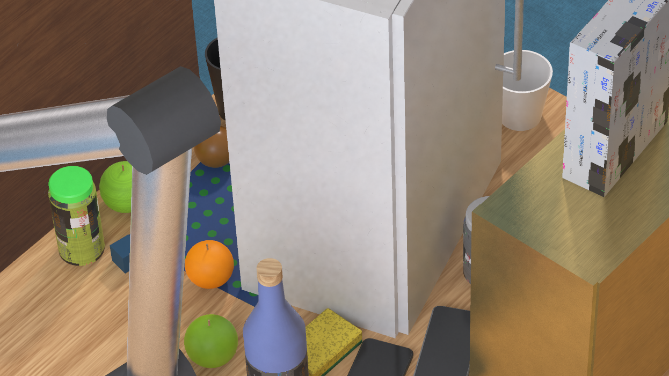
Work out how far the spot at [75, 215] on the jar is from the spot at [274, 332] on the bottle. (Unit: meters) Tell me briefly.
Around 0.41 m, point to point.
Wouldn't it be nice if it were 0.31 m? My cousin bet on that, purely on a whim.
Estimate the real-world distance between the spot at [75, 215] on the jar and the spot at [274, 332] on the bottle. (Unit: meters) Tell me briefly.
Close to 0.41 m.
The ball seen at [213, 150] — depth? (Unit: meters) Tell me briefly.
About 3.25 m.
